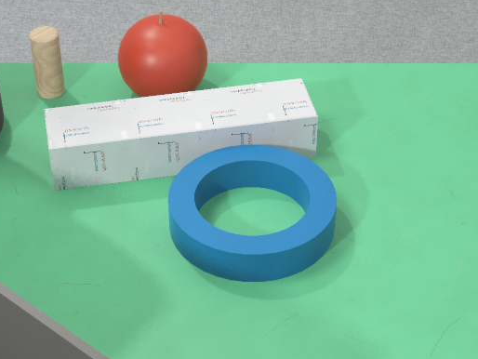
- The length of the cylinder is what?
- It's about 5.6 centimeters long.
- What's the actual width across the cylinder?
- That'd be about 2 centimeters.
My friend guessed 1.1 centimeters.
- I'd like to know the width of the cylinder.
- Somewhere near 2 centimeters.
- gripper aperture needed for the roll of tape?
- I'd estimate 10.7 centimeters.
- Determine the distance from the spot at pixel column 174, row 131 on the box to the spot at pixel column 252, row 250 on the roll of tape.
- About 11.7 centimeters.
